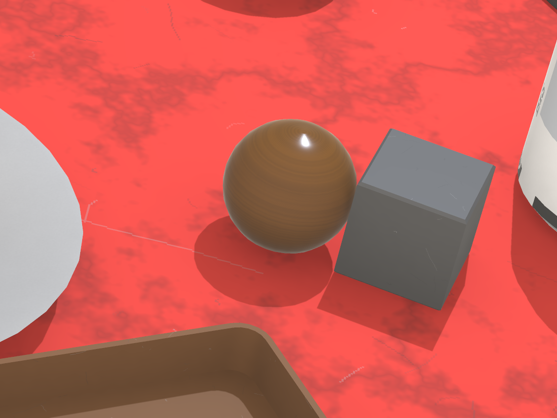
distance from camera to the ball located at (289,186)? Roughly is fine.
104 cm
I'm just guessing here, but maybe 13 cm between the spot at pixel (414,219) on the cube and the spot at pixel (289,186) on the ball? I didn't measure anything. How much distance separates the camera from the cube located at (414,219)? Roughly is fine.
104 cm
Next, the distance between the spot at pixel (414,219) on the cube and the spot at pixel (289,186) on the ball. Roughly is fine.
5 cm
